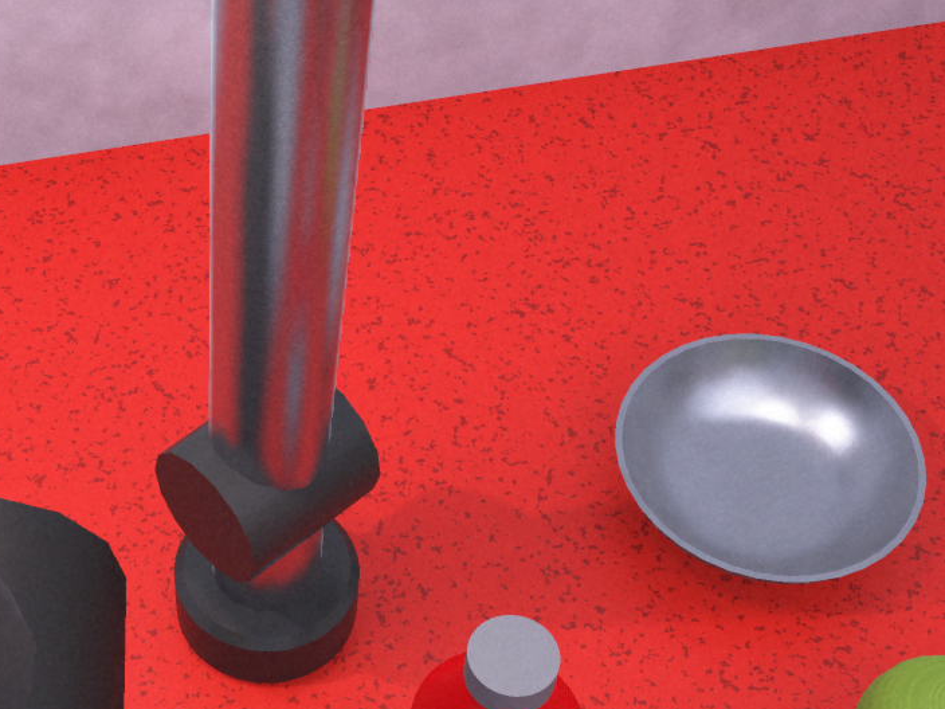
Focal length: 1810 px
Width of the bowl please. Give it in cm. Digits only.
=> 13.2
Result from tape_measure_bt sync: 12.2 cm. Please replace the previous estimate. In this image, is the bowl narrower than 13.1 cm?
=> Yes.
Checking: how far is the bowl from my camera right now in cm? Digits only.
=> 75.8
